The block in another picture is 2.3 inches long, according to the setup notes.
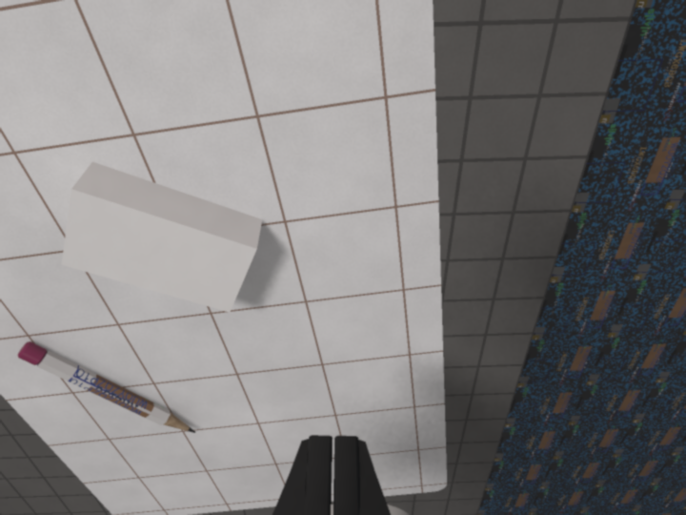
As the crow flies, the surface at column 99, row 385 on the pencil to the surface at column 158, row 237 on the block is 4.6 inches.
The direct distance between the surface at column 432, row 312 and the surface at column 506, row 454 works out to 56.8 inches.
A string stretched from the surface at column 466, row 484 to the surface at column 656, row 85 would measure 30.1 inches.
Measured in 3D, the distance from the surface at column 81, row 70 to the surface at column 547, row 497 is 74.2 inches.
